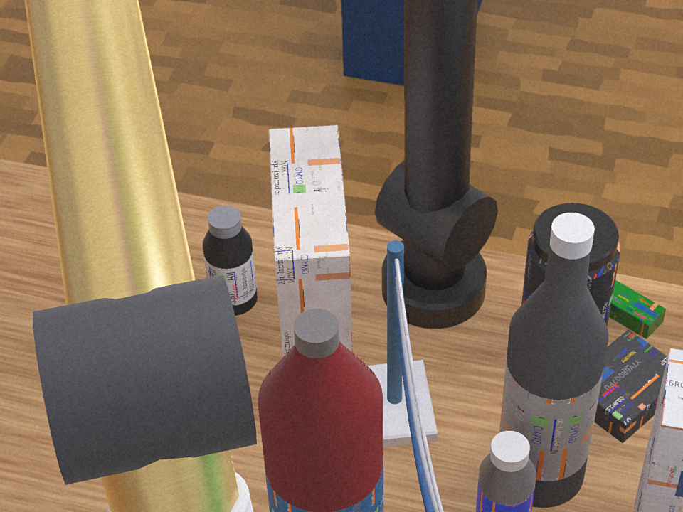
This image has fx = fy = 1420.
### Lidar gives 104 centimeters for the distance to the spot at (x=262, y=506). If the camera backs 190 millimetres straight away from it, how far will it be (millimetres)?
1230 millimetres

